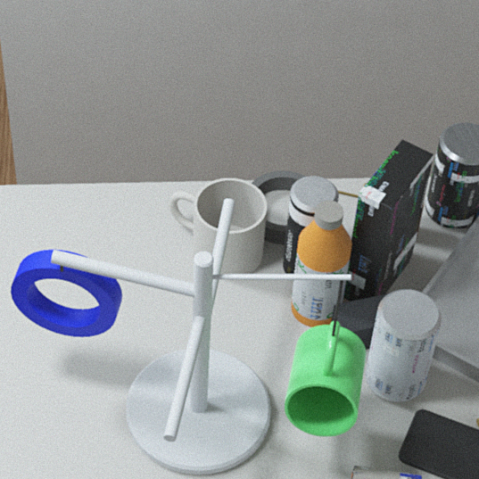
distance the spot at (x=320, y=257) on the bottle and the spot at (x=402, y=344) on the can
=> 0.13m.
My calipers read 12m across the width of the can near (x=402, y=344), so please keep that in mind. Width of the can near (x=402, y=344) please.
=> About 0.06m, going by the photo. Is 12m a typo?
